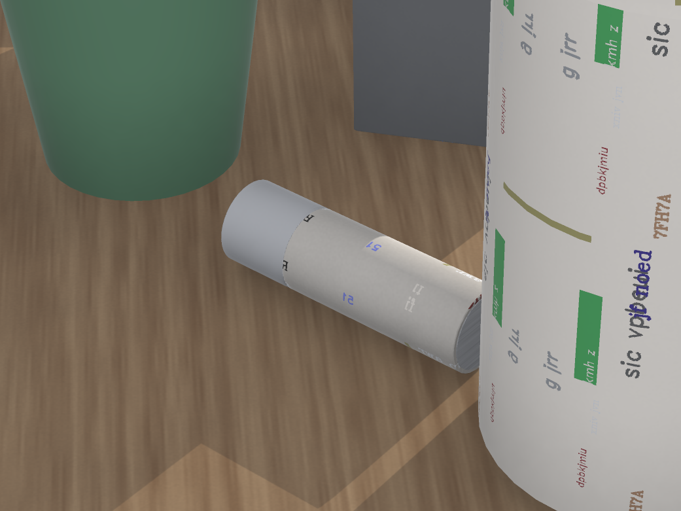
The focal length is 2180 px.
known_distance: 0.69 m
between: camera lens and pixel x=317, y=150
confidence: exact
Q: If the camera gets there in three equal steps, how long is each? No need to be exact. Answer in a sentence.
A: Going by the figure you gave, it's 0.23 m.
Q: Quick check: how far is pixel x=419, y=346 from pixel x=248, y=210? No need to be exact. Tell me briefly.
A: Straight line: 0.07 m.
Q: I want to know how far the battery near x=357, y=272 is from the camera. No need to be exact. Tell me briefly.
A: Depth: 0.6 m.
